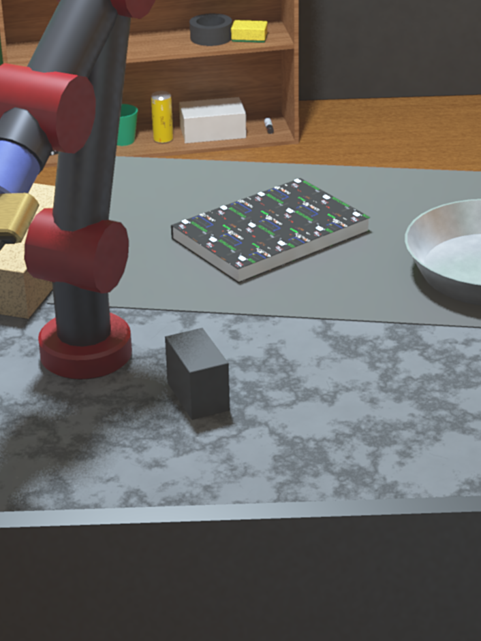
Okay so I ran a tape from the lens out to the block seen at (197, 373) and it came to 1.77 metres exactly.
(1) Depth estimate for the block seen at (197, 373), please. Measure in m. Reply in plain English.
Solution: It's 1.77 metres away.
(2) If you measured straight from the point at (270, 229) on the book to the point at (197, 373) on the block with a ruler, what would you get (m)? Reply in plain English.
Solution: Straight line: 0.42 metres.
